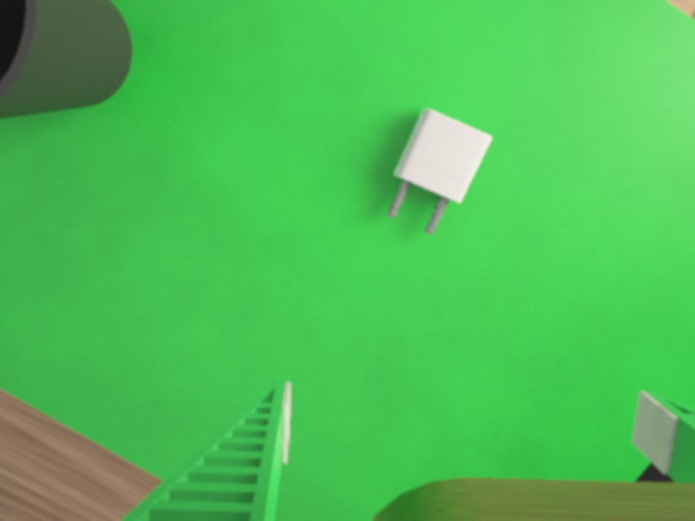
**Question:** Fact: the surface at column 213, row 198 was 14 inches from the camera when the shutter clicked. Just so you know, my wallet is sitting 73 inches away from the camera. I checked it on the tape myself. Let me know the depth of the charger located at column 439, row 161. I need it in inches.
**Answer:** 13.1 inches.

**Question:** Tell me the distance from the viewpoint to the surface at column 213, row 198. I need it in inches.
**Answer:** 14 inches.

